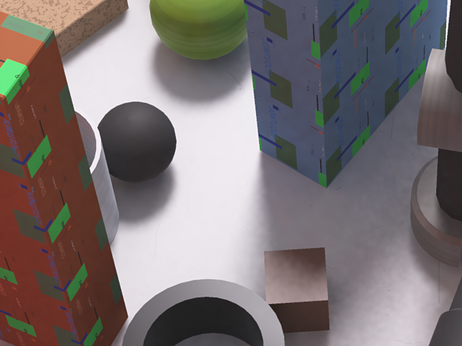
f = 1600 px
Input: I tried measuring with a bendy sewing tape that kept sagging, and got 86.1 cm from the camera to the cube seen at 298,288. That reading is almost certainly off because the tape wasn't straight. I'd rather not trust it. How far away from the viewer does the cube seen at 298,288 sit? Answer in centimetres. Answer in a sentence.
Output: It's roughly 103.3 cm from the lens.
